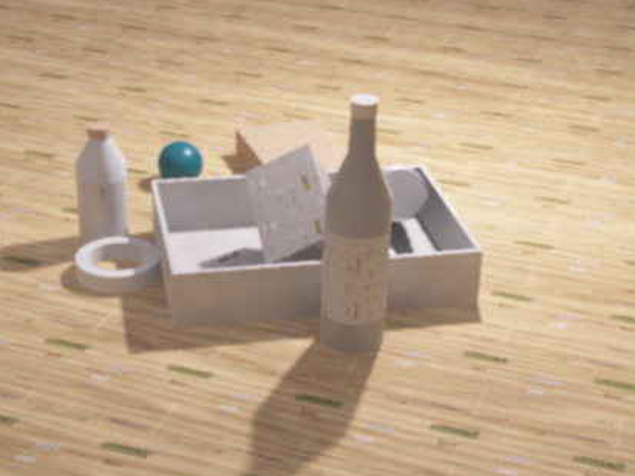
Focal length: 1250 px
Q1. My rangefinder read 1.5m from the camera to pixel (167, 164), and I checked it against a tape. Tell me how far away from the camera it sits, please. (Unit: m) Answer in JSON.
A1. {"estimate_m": 1.5}

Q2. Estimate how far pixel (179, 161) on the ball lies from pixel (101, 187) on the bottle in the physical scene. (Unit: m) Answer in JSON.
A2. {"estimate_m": 0.18}

